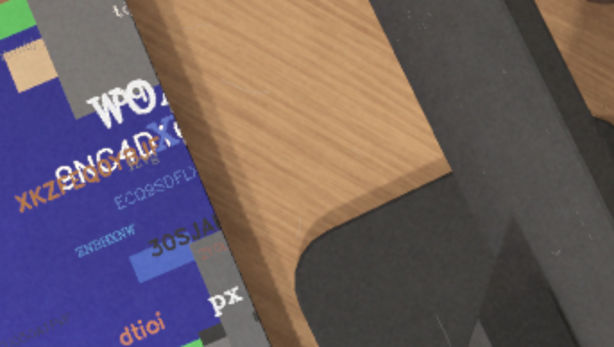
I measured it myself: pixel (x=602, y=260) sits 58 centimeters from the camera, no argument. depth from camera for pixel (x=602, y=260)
58 centimeters.
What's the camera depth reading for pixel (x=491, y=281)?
About 101 centimeters.
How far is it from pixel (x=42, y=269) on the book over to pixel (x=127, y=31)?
About 11.6 centimeters.
